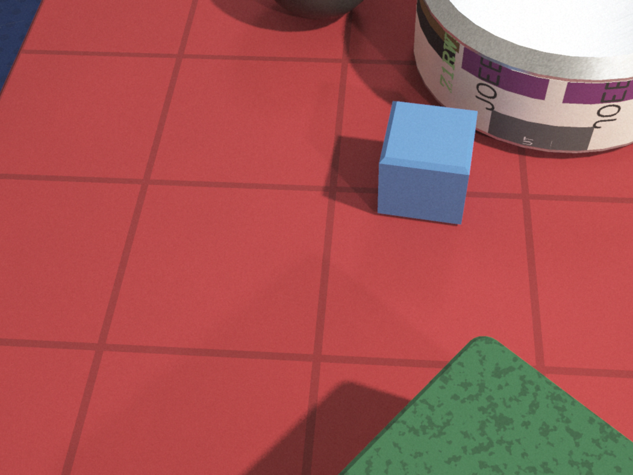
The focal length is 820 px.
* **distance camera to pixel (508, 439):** 14.3 centimetres
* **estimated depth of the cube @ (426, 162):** 20.3 centimetres
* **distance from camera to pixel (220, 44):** 26.7 centimetres
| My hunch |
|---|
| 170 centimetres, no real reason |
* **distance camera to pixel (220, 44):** 26.7 centimetres
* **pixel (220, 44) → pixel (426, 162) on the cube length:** 9.7 centimetres
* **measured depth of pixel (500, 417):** 14.5 centimetres
